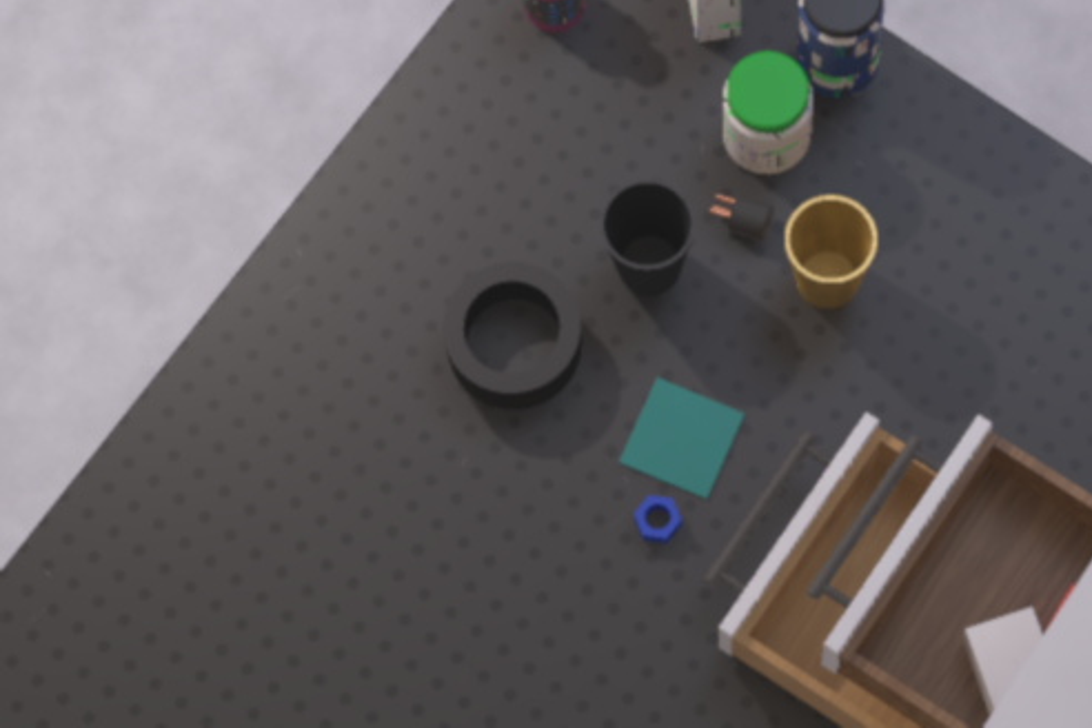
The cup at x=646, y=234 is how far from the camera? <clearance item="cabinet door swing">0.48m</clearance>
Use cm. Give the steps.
Real size ≈ 7.1 cm
Opposite edges: (602, 237), (691, 237)
Size in the image = 691 - 602 = 89 px
Focal length ≈ 3910 px
Distance = focal length × real size / size in the image = 3910 × 7.1 / 89 = 311.9 cm
